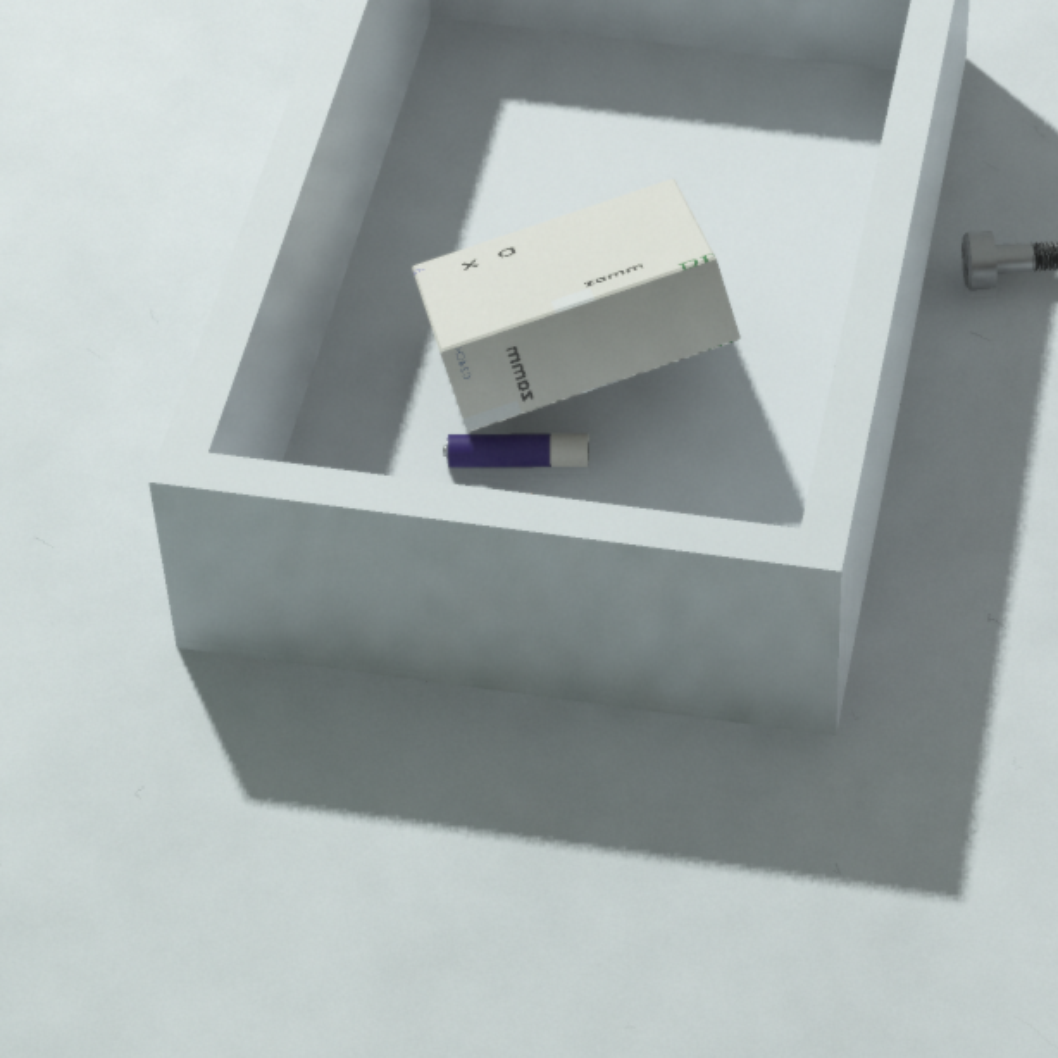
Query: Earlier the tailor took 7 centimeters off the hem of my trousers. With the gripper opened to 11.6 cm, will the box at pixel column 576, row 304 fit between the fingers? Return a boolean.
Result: true
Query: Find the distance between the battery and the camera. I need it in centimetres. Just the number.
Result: 119.7
